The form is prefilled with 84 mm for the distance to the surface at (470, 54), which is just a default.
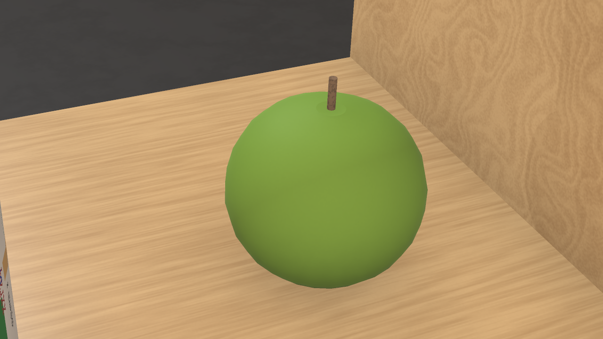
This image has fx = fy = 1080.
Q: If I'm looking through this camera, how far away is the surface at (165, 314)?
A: 324 mm
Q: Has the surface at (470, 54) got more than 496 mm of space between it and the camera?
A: No
